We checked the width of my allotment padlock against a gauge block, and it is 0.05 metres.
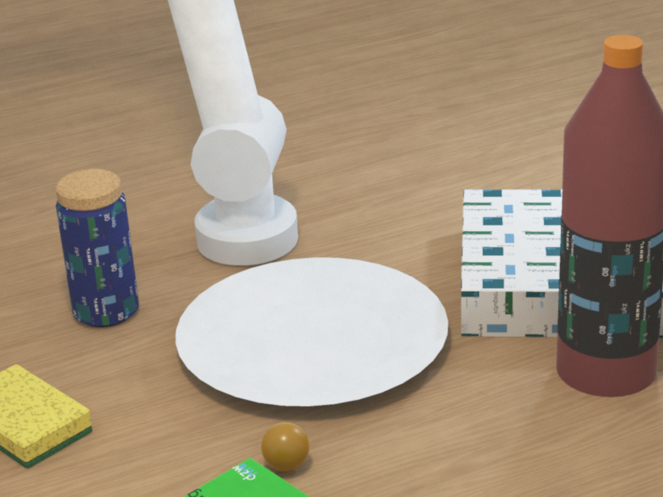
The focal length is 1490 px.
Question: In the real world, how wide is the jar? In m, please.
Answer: 0.06 metres or so.

